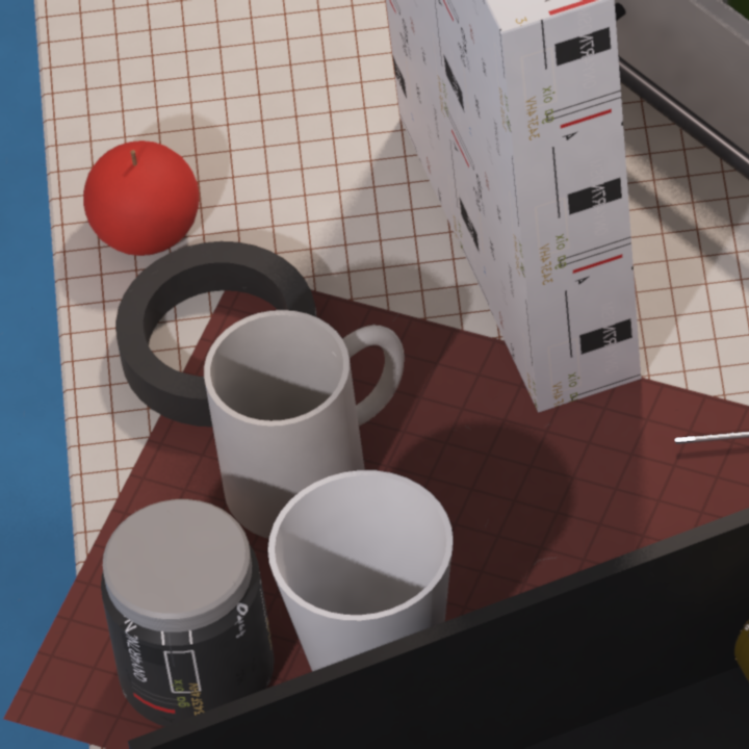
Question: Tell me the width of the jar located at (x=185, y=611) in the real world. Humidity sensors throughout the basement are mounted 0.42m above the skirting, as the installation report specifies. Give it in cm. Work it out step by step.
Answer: Depth ≈ 276.6 cm
Opposite edges: (108, 625), (262, 593)
Span in the image = sqrt((262 - 108)^2 + (625 - 593)^2) = 157 px
Focal length ≈ 5640 px
True span = depth * span in the image / focal length = 276.6 * 157 / 5640 = 7.7 cm
